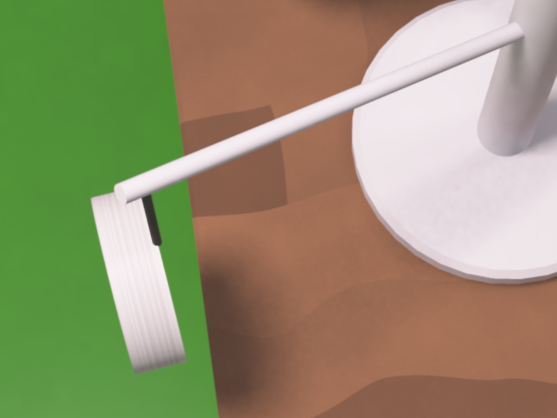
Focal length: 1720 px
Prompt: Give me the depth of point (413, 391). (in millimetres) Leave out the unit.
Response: 713

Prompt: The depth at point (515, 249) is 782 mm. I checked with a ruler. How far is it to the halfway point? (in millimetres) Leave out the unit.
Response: 391

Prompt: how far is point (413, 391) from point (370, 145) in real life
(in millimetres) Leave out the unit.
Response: 115

